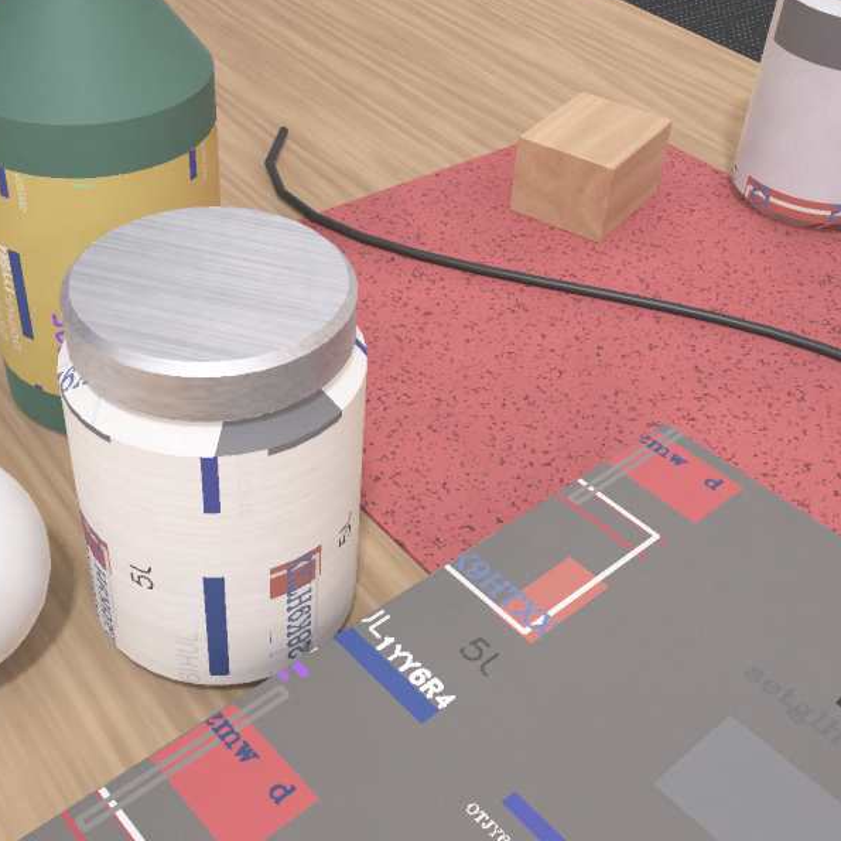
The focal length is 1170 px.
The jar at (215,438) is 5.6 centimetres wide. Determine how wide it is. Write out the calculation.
Actual span = 5.6 cm (as stated)
So the width is 5.6 cm.
